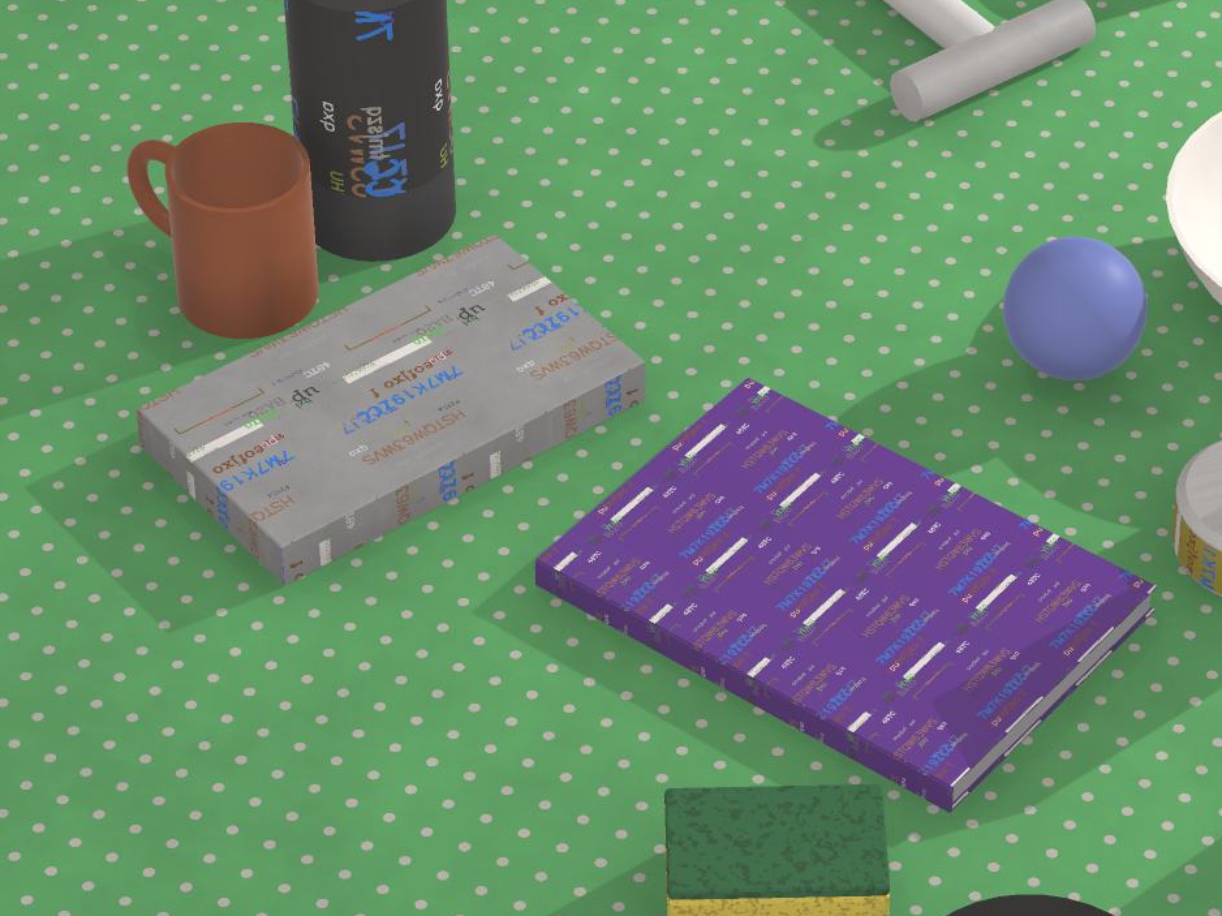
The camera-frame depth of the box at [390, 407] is 2.17 metres.
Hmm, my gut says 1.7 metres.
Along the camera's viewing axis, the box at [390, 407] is 2.17 metres out.
